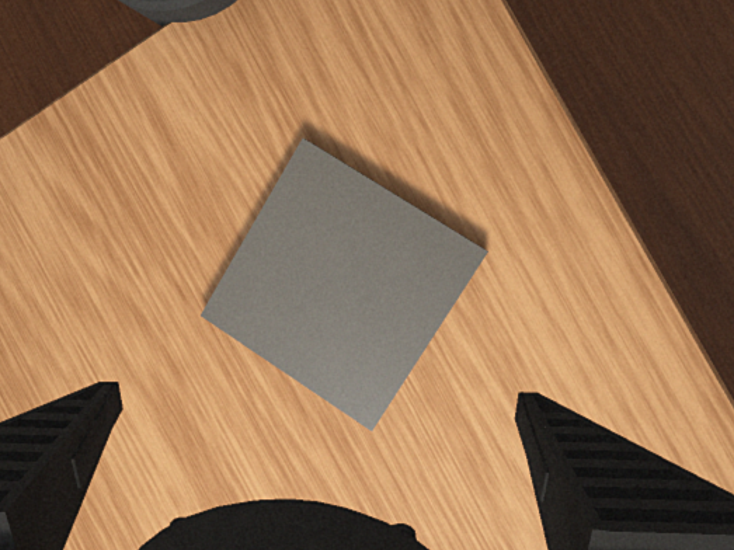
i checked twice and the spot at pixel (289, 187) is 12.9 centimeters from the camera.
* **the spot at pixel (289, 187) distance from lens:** 12.9 centimeters.
